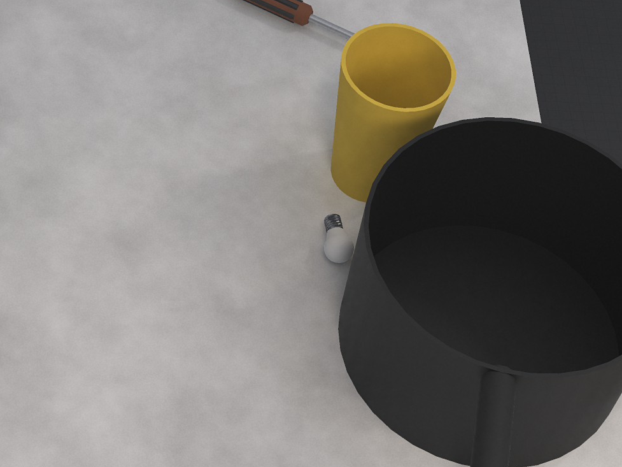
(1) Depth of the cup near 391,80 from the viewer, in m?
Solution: 1.35
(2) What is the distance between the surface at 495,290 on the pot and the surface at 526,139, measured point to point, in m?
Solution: 0.11
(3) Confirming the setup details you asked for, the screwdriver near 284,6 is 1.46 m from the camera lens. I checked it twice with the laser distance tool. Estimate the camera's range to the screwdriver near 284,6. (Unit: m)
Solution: 1.46
